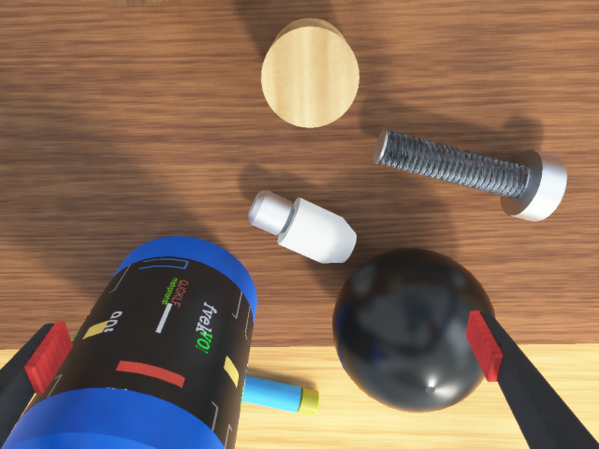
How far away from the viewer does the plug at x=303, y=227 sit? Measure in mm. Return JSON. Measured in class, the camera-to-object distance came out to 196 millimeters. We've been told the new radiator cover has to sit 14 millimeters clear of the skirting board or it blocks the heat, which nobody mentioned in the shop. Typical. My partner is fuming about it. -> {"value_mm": 196}
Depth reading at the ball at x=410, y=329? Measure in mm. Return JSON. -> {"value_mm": 170}
